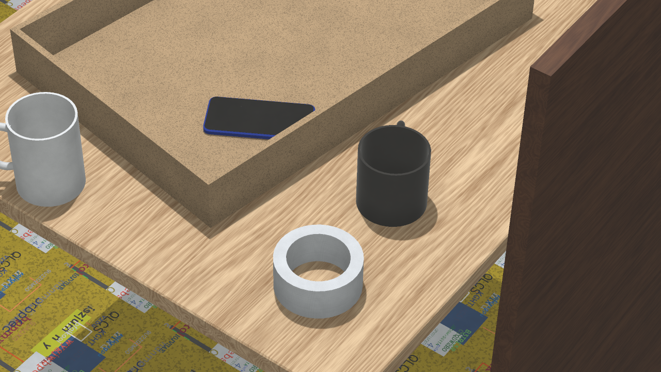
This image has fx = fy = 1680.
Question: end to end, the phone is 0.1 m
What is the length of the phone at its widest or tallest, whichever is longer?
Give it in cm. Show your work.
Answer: True size: about 10.0 cm (from the question)
There's nothing to calculate: the length is 10.0 cm.
